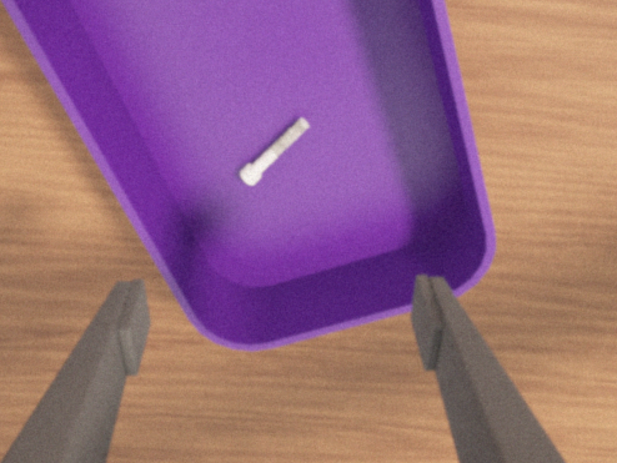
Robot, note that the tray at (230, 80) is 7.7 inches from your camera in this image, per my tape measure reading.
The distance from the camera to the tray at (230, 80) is 7.7 inches.
